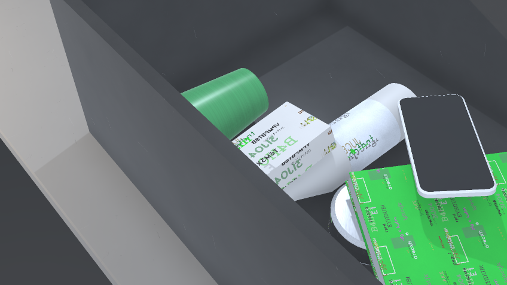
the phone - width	7 cm.
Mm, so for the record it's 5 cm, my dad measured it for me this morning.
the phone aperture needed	5 cm.
